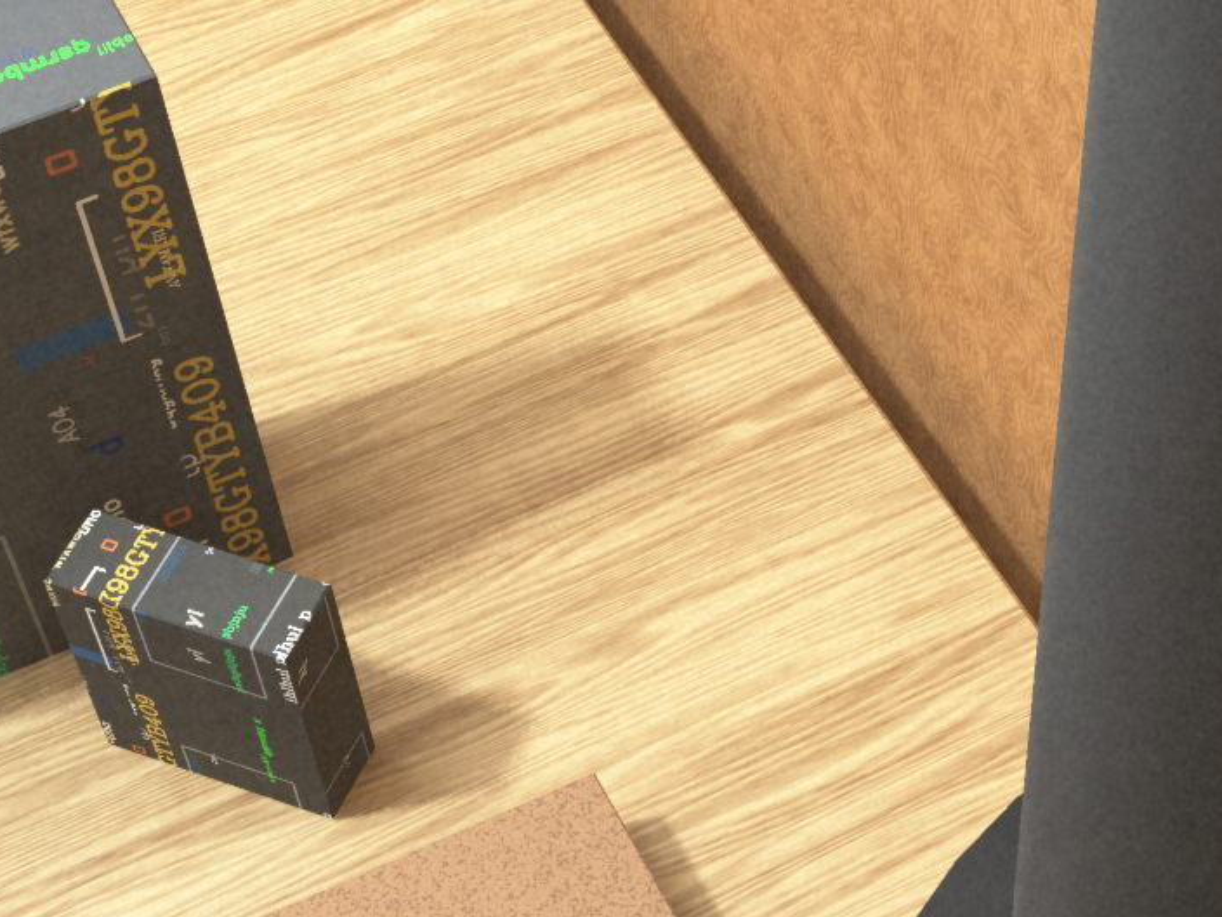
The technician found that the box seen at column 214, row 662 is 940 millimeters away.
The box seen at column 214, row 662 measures 98 millimeters across.
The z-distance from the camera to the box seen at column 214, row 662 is 940 millimeters.
